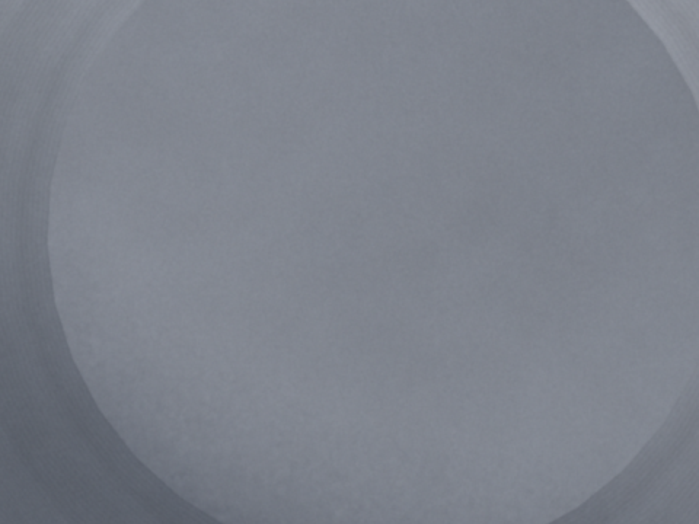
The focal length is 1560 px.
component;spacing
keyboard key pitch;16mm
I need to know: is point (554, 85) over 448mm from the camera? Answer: No.
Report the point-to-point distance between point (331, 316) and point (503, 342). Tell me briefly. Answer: Measured point to point, point (331, 316) and point (503, 342) are 31mm apart.
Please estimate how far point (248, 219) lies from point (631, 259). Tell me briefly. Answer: Going straight from point (248, 219) to point (631, 259) covers 69mm.
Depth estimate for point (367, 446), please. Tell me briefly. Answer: The distance from the camera to point (367, 446) is 272mm.
